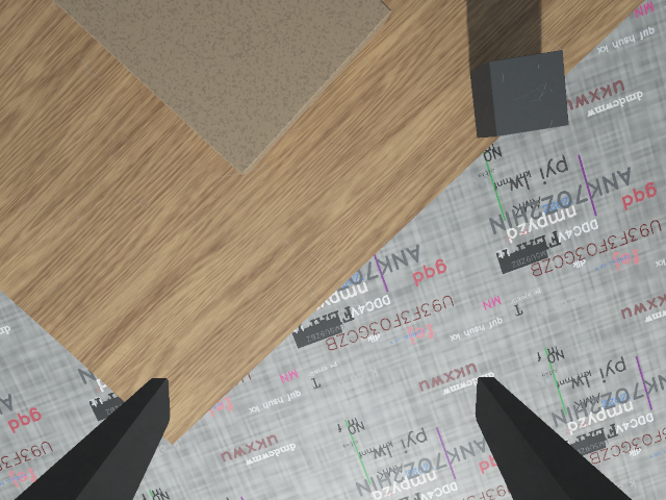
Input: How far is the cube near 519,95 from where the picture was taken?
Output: 0.417 m
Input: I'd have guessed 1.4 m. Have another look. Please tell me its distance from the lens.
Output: 0.417 m
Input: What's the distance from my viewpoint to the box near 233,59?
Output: 0.409 m
